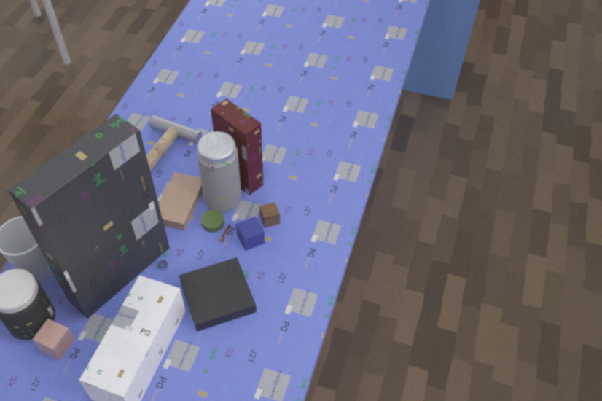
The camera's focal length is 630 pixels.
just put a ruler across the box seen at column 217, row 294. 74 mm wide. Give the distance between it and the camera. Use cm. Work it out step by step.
True size = 7.4 cm (your figure)
Edges: (187, 303), (247, 283)
Apparent size = √((247 − 187)² + (303 − 283)²) = 63 px
Depth = focal length × true size / apparent size = 630 × 7.4 / 63 = 74.0 cm
